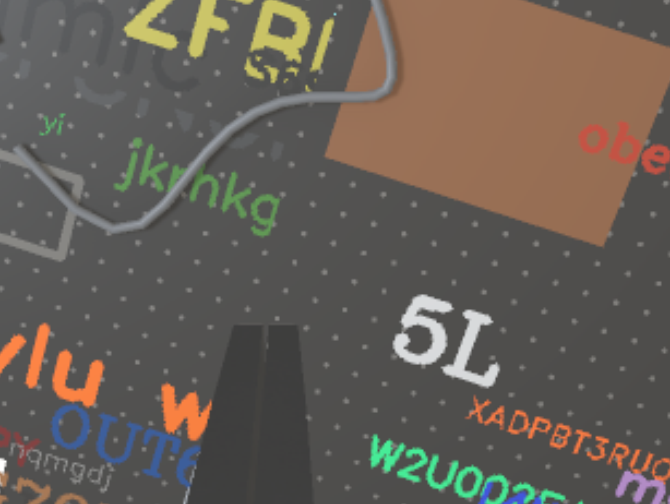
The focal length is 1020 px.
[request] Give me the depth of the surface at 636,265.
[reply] 38.8 cm
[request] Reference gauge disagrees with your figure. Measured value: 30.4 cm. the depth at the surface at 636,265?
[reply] 30.4 cm
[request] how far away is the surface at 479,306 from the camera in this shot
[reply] 31.1 cm
